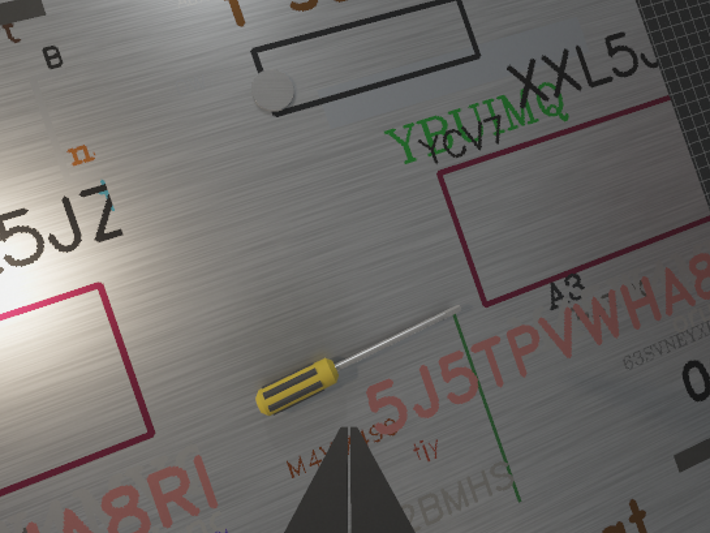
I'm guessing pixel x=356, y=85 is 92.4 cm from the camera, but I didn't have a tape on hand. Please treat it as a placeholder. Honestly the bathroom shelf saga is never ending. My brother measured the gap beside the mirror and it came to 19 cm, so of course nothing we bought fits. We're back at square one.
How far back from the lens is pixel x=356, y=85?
26.3 cm

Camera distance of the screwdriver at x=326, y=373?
23.8 cm

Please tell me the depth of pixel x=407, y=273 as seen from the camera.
26.2 cm

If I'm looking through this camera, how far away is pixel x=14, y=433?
23.1 cm

